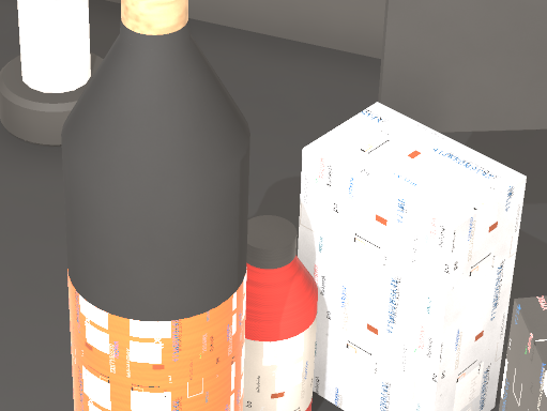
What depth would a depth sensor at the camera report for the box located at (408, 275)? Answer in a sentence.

The distance between the lens and the box located at (408, 275) is 37 inches.

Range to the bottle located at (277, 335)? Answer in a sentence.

Relative to the camera, the bottle located at (277, 335) sits at a depth of 38 inches.

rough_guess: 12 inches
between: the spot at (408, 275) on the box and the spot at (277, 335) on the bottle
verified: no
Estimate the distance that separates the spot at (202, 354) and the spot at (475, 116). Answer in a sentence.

The segment joining the spot at (202, 354) and the spot at (475, 116) has a length of 9 inches.

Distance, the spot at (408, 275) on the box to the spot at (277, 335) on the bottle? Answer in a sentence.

Going straight from the spot at (408, 275) on the box to the spot at (277, 335) on the bottle covers 3 inches.

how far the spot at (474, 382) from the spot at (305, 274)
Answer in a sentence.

The 3D distance between the spot at (474, 382) and the spot at (305, 274) comes to 5 inches.

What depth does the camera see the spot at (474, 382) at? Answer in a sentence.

In camera coordinates, the spot at (474, 382) has a depth of 40 inches.

